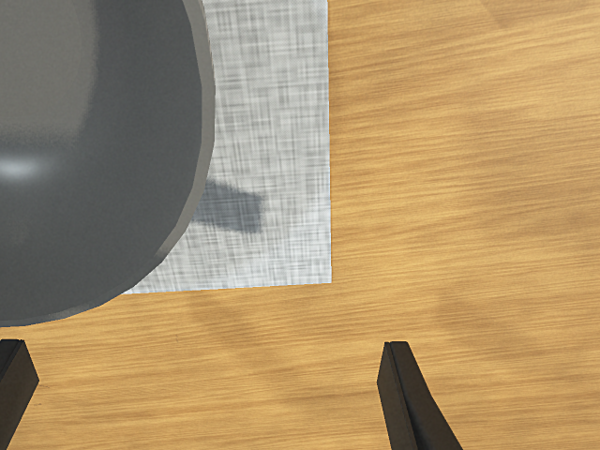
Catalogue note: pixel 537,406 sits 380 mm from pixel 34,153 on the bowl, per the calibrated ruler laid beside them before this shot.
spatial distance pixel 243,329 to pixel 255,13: 195 mm
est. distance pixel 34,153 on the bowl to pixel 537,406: 380 mm
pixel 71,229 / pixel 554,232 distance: 251 mm
